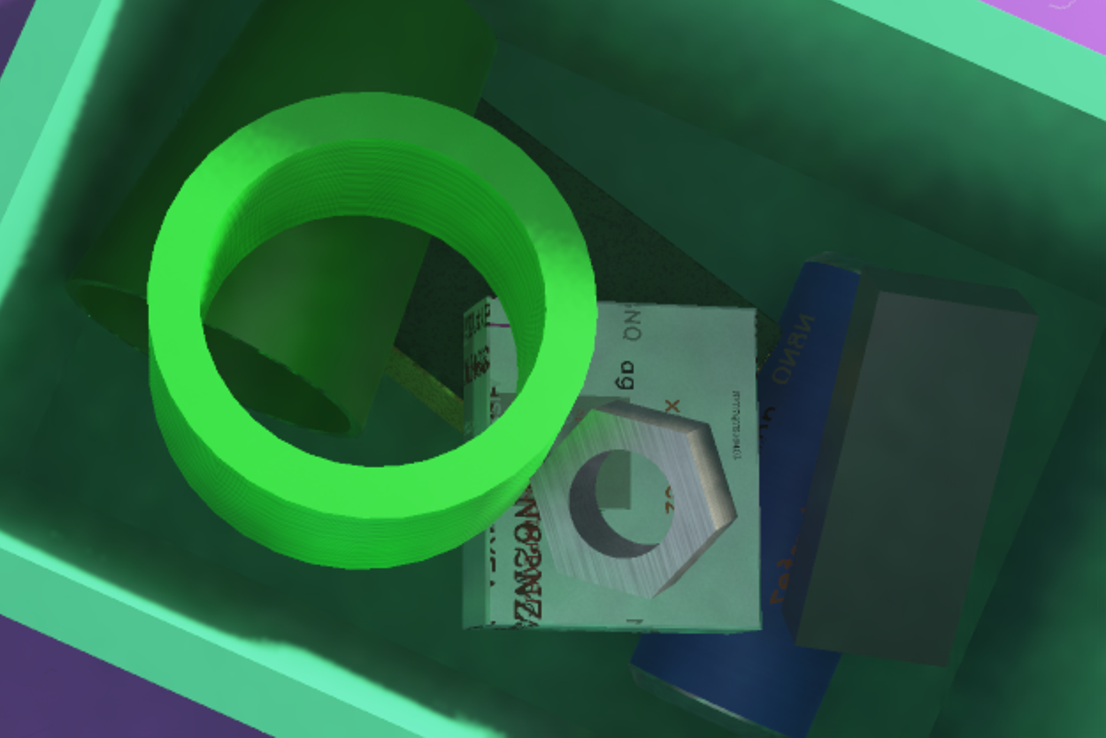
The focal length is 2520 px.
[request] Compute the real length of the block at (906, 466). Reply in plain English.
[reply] Maybe 10.2 centimetres.
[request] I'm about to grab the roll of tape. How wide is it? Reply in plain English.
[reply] Maybe 9.7 centimetres.
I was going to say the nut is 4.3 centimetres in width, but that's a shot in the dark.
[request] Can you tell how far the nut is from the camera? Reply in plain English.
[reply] About 57.4 centimetres.
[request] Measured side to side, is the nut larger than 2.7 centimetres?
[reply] yes
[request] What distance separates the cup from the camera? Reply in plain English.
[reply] Somewhere near 60.6 centimetres.
